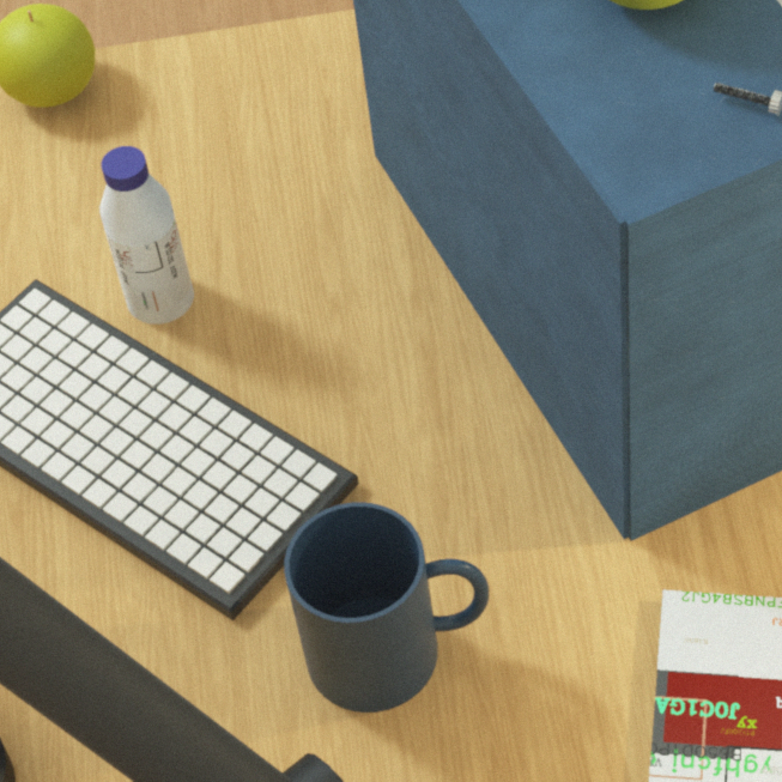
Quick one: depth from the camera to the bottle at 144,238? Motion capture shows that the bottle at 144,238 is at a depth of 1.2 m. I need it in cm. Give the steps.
Distance from the camera ≈ 120.0 cm (given)
So the depth is 120.0 cm.
